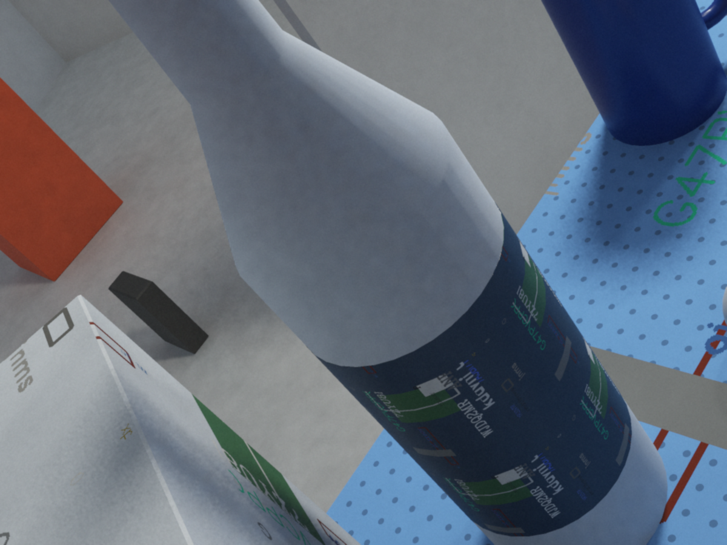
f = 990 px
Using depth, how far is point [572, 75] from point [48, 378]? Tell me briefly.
roughly 179.3cm
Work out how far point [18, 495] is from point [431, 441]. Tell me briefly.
It comes to 13.5cm.
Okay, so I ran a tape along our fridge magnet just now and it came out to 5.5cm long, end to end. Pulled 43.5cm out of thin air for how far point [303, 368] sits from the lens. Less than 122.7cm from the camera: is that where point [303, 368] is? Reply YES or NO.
NO.
